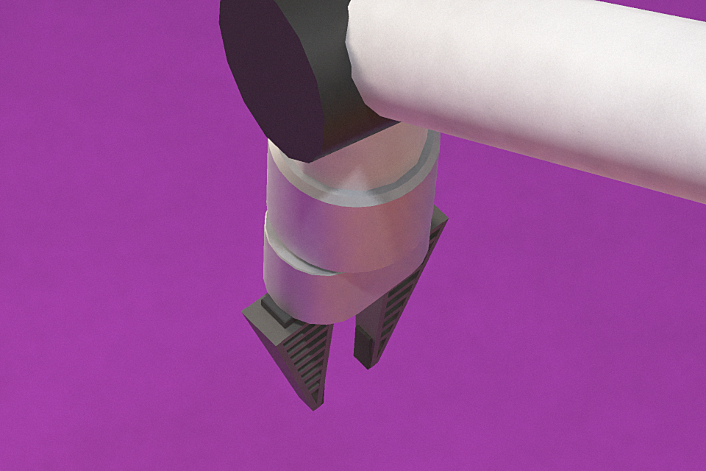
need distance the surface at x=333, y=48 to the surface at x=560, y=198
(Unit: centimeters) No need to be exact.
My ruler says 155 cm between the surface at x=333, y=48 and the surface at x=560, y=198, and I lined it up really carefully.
155 cm
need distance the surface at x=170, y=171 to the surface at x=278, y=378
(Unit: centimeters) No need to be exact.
30 cm
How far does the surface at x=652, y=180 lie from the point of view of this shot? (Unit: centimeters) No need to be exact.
107 cm
